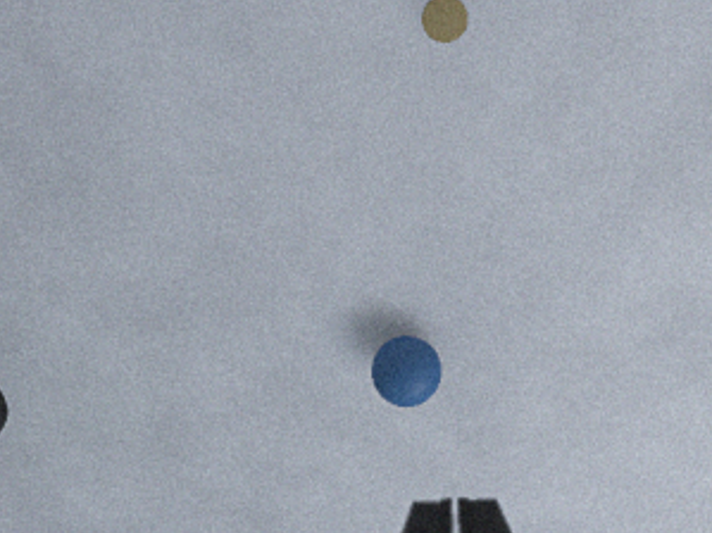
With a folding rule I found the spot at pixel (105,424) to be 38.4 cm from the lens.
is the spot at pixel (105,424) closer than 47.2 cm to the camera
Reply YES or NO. YES
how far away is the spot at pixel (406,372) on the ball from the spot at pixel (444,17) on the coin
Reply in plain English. I get 14.6 cm.
